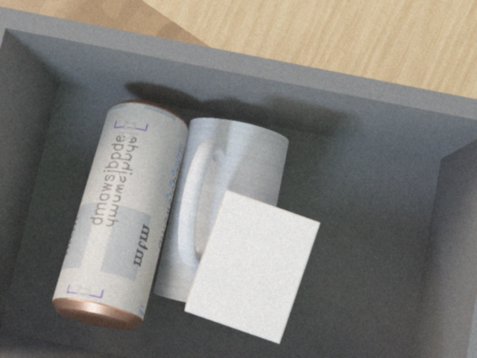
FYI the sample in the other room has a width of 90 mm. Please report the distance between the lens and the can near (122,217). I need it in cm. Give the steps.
True size ≈ 5.2 cm
Edge pixels: (81, 203), (166, 224)
Apparent size = √((166 - 81)² + (224 - 203)²) = 88 px
Focal length ≈ 700 px
Distance from the camera = focal length × true size / apparent size = 700 × 5.2 / 88 = 41.4 cm
